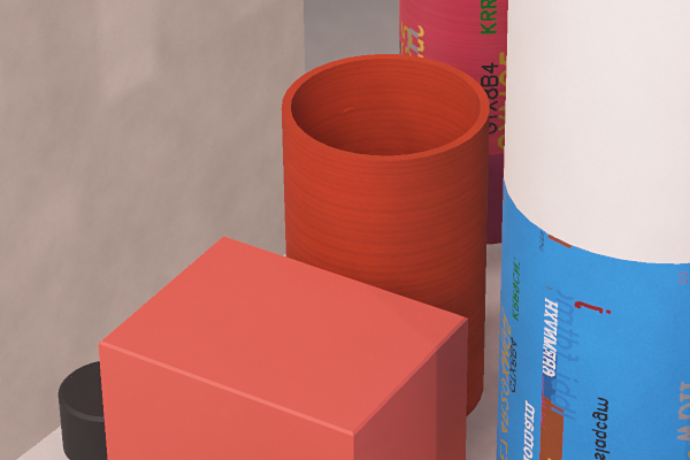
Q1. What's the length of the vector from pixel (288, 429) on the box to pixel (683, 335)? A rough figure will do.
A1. approximately 13 cm

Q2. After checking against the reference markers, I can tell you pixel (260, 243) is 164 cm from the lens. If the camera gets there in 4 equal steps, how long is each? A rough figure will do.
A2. 41 cm

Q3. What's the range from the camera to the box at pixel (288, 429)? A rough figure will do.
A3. approximately 76 cm

